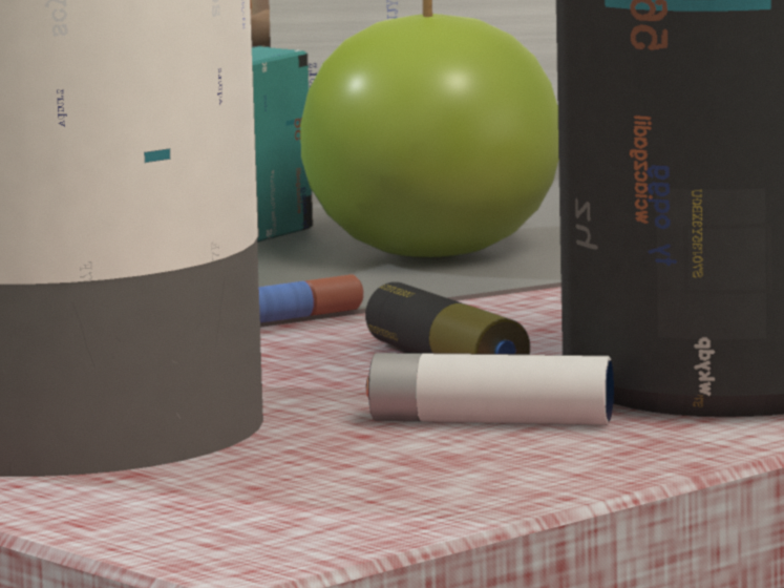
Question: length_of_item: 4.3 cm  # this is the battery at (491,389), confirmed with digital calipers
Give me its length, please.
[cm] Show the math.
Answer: Actual size ~ 4.3 cm, as given
Answer: 4.3 cm
